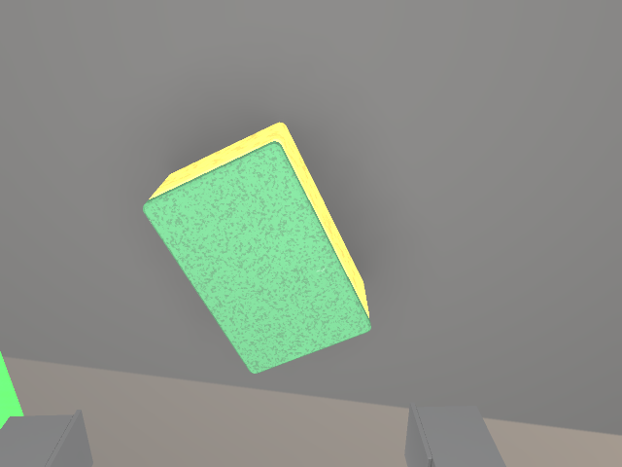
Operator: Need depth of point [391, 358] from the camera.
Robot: 25.3 cm
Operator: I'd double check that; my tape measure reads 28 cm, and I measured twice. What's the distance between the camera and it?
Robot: 28 cm
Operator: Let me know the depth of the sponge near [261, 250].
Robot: 20.5 cm
